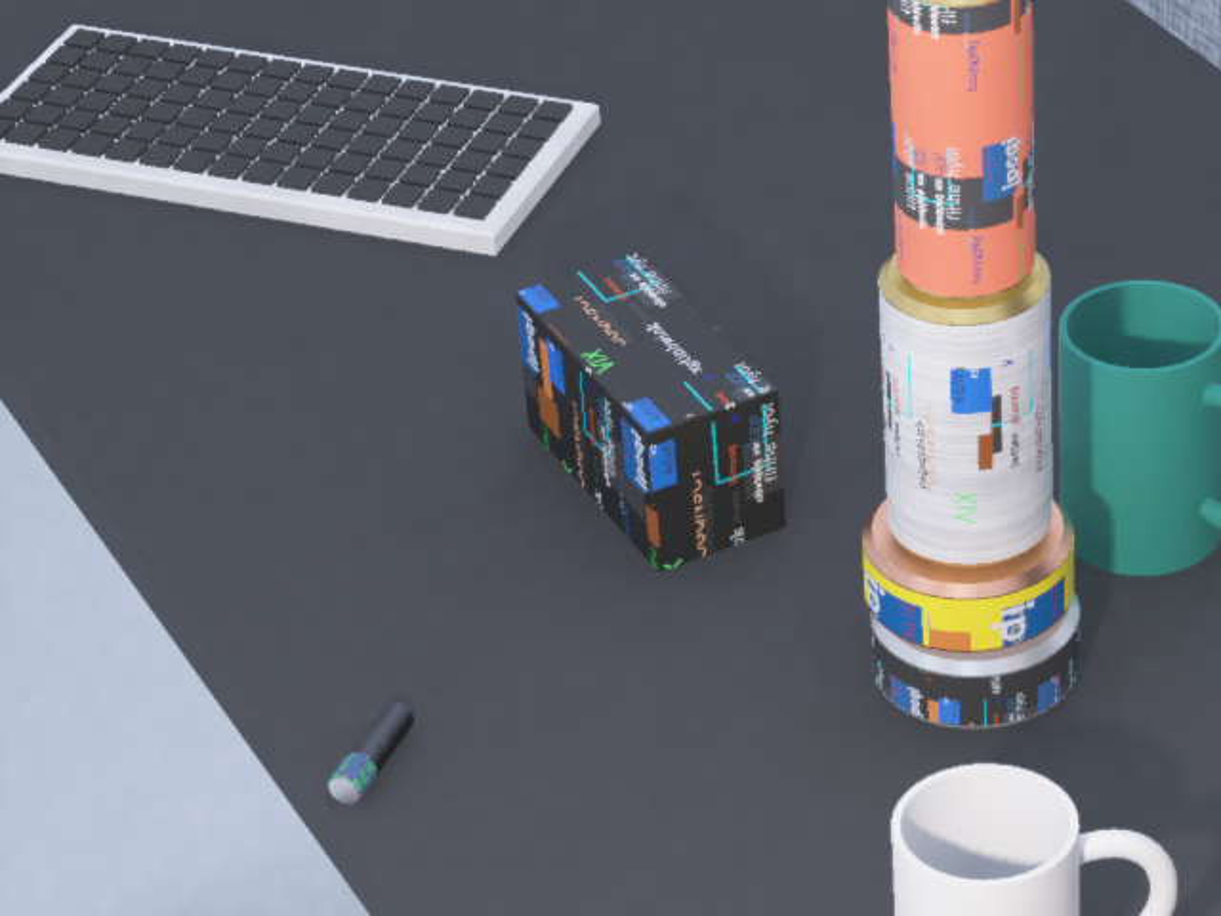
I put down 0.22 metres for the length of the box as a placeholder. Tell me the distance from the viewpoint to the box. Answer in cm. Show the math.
Physical size ≈ 15.1 cm
Edge pixels: (542, 284), (764, 533)
Size in pixels = sqrt((764 - 542)^2 + (533 - 284)^2) = 334 px
Focal length ≈ 3980 px
Distance from the camera = focal length * physical size / size in pixels = 3980 * 15.1 / 334 = 179.9 cm
